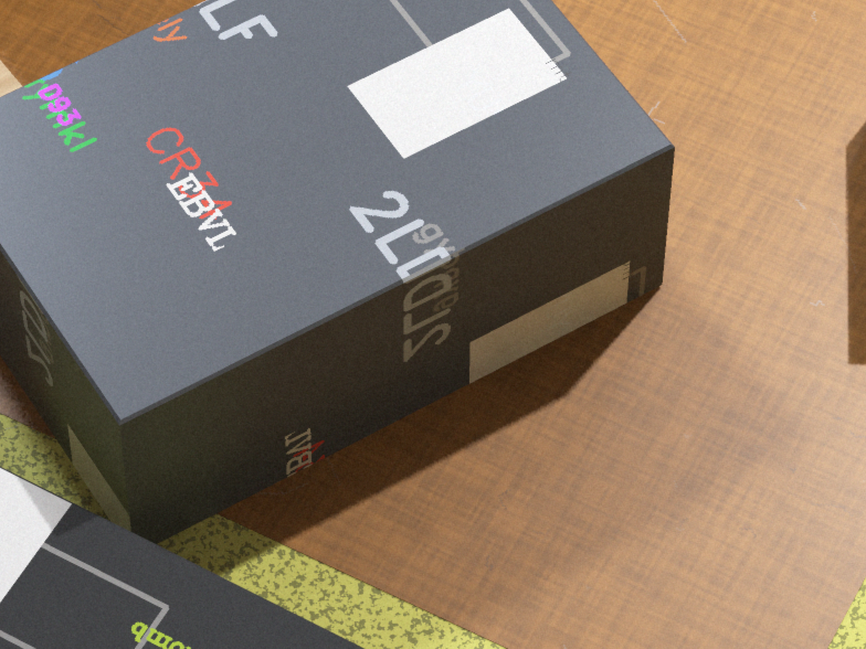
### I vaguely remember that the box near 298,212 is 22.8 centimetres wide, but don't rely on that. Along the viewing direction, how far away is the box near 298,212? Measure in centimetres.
91.8 centimetres

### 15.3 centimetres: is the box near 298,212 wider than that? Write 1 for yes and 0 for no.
0

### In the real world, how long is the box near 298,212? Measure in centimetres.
16.8 centimetres

